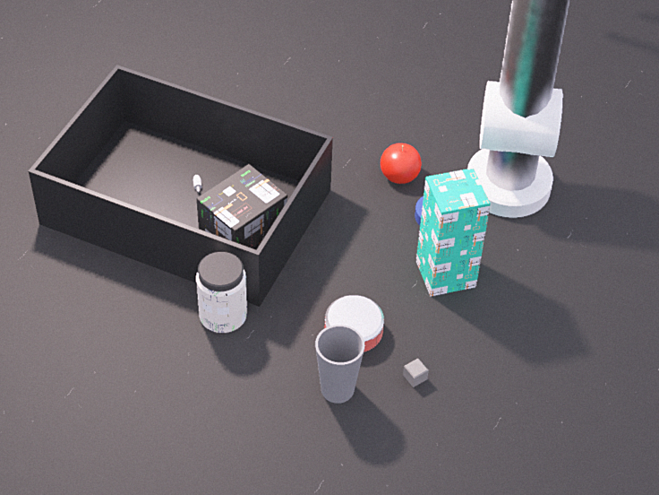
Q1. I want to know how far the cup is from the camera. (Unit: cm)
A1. 184cm.

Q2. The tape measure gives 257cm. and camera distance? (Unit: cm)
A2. 257cm.

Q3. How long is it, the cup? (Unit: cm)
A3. 16cm.

